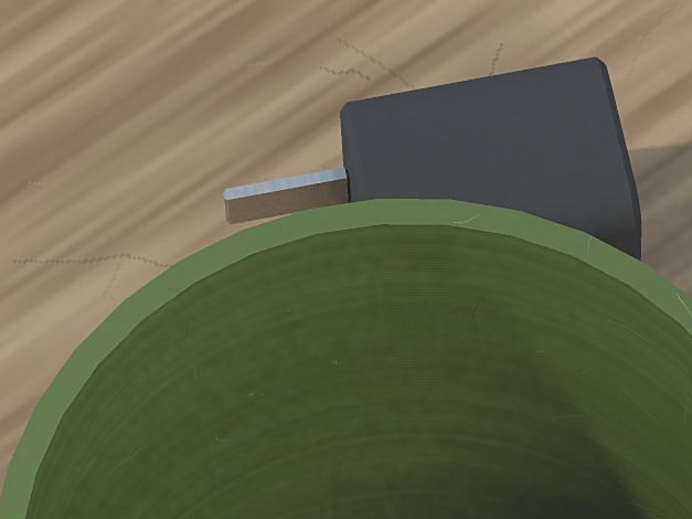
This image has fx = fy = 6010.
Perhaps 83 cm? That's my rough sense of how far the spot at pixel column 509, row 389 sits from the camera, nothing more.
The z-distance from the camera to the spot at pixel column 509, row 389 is 64.9 cm.
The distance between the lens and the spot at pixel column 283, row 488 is 66.8 cm.
